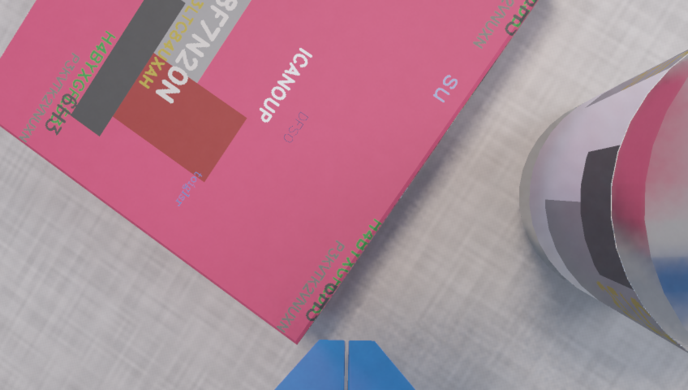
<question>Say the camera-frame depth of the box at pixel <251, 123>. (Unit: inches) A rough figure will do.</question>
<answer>5 inches</answer>
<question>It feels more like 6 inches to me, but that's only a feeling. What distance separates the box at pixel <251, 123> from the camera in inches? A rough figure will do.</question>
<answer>5 inches</answer>
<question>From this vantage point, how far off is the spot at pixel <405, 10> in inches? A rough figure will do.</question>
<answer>5 inches</answer>
